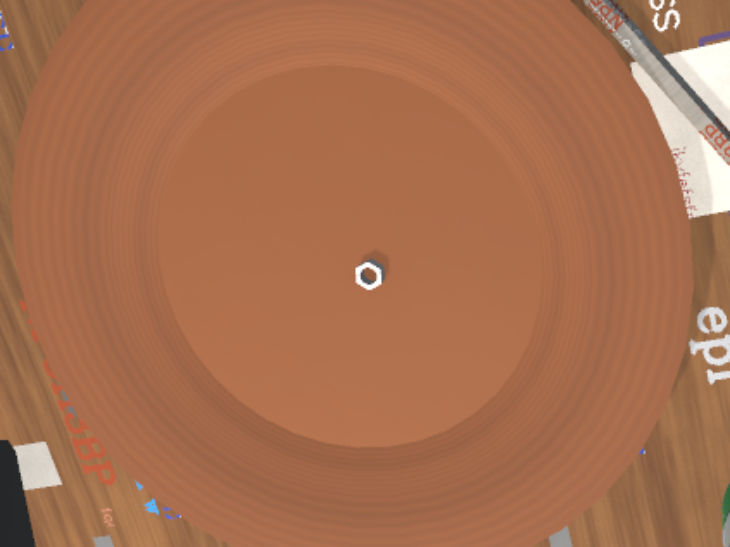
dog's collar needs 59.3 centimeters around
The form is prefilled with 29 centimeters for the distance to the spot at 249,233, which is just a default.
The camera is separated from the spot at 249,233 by 42.5 centimeters.
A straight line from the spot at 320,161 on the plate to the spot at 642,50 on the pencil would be 12.3 centimeters long.
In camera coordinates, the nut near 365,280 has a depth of 41.4 centimeters.
